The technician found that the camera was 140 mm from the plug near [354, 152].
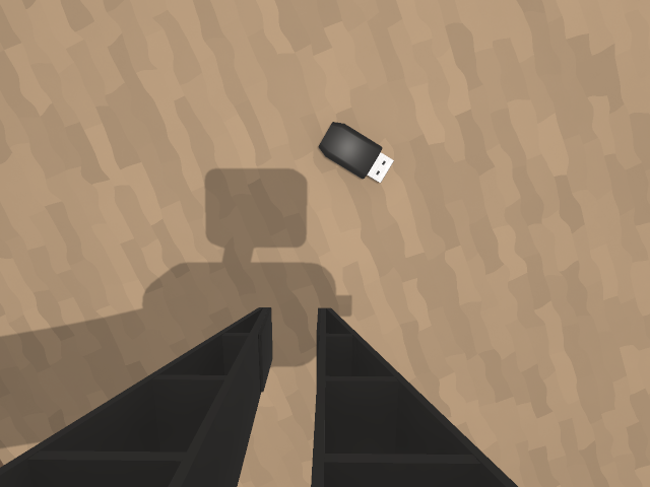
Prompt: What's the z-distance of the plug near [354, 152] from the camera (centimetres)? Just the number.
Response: 14

